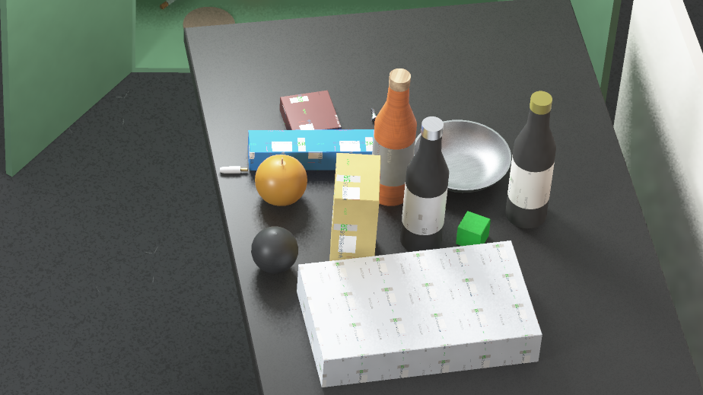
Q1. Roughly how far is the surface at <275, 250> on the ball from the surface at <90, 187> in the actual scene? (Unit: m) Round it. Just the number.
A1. 1.1

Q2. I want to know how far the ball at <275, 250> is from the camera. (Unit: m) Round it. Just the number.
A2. 4.4

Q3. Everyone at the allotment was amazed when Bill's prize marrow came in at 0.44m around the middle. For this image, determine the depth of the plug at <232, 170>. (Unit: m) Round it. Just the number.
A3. 4.6

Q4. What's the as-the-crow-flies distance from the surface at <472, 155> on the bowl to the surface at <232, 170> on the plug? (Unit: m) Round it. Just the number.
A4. 0.4

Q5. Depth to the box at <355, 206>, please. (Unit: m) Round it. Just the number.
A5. 4.3

